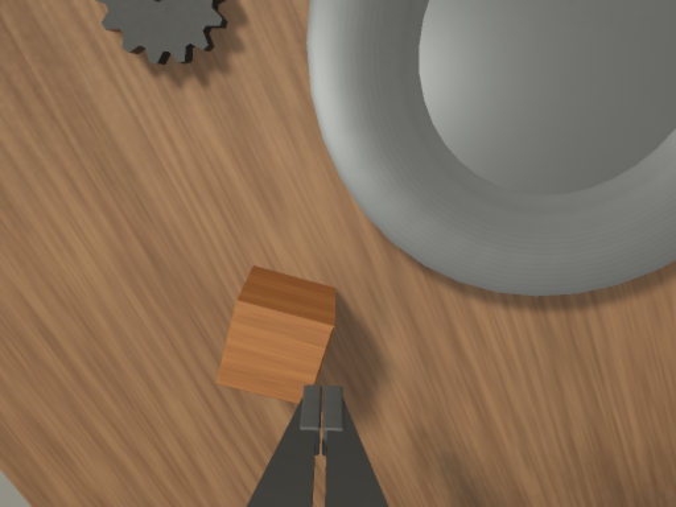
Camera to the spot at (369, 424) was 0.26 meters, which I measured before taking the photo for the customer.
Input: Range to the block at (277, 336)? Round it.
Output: 0.2 meters
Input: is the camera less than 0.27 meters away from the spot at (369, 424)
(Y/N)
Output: Y
